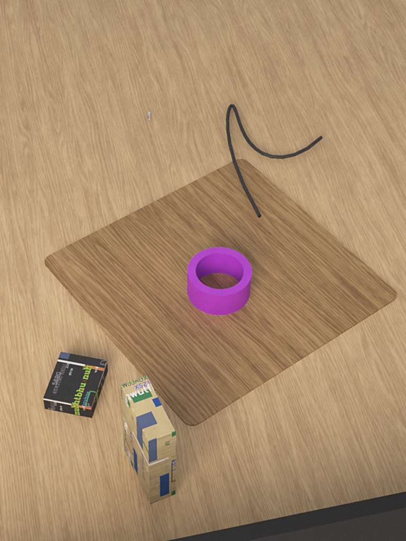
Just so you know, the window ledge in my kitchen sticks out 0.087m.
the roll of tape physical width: 0.1m
